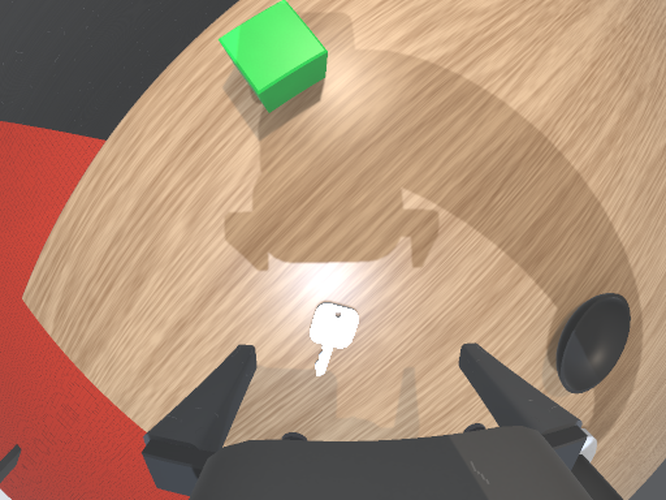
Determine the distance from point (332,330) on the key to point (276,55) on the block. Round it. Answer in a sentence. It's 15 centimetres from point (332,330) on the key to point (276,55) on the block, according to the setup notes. The 3D distance between point (332,330) on the key and point (276,55) on the block comes to 15 centimetres.
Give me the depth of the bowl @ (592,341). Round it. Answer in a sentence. The distance between the lens and the bowl @ (592,341) is 20 centimetres.
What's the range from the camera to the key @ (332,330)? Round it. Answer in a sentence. In camera coordinates, the key @ (332,330) has a depth of 19 centimetres.
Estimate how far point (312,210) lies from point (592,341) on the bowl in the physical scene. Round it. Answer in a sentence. As the crow flies, point (592,341) on the bowl to point (312,210) is 25 centimetres.
